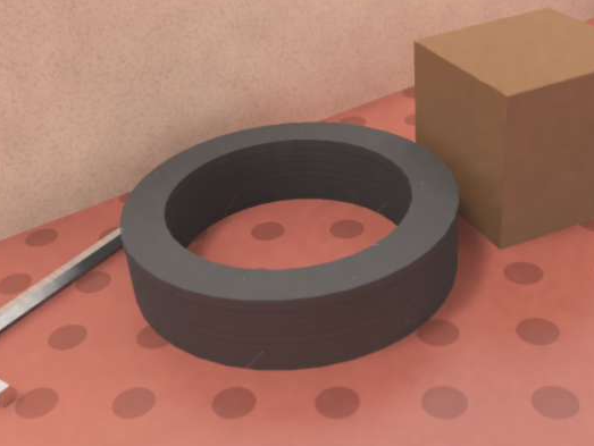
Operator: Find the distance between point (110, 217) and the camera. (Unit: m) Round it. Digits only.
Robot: 0.31
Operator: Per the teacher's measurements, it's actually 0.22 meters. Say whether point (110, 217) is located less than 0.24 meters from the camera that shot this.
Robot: Yes.
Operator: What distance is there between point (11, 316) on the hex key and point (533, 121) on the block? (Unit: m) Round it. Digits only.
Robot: 0.12
